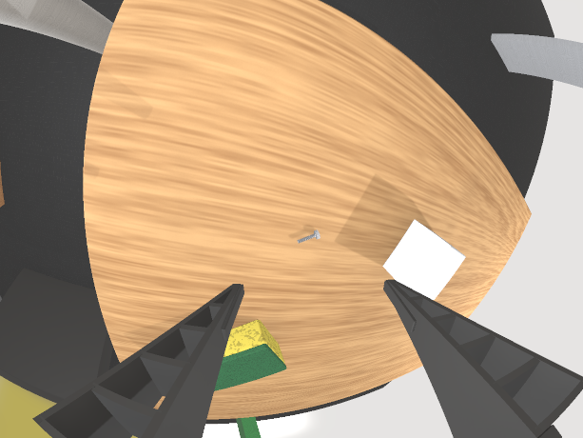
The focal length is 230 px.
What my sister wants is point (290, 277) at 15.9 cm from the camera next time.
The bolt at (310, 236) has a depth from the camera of 17.8 cm.
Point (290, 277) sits 19.8 cm from the camera.
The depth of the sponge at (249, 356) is 18.2 cm.
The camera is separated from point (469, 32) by 96.4 cm.
